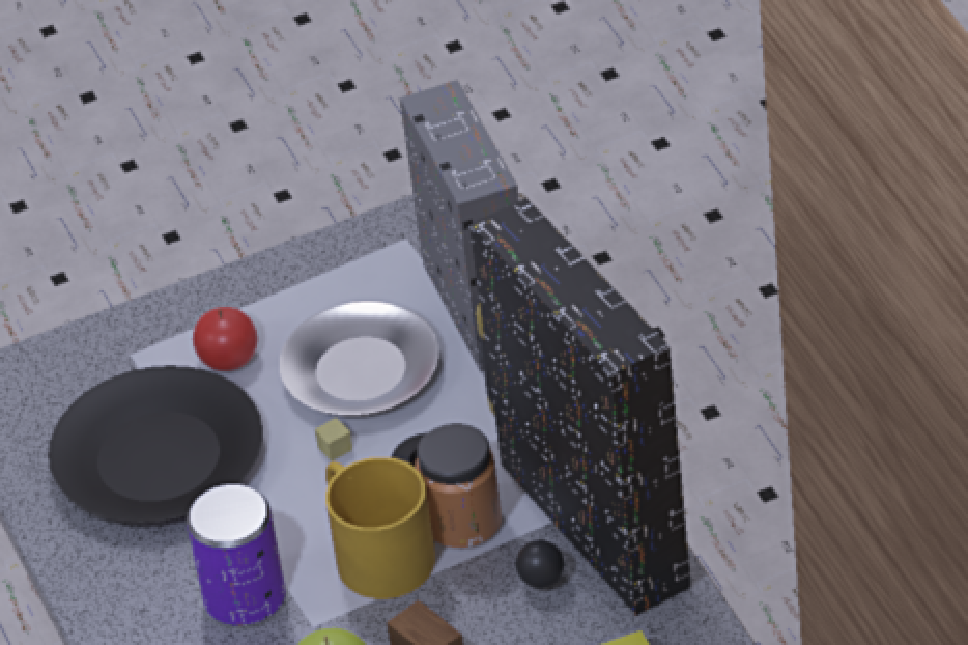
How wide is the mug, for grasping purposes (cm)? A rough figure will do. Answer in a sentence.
The width of the mug is 9 centimeters.
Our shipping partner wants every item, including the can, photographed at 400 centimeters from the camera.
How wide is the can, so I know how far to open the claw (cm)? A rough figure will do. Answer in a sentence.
The true width of the can is 7 centimeters.
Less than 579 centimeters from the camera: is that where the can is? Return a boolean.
True
